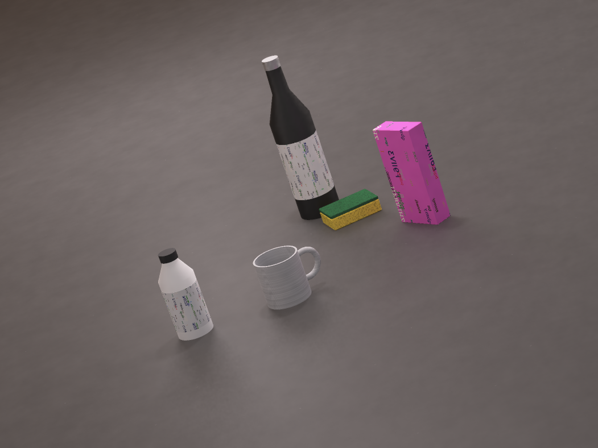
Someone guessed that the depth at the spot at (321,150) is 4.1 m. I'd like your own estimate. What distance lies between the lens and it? Depth: 3.42 m.
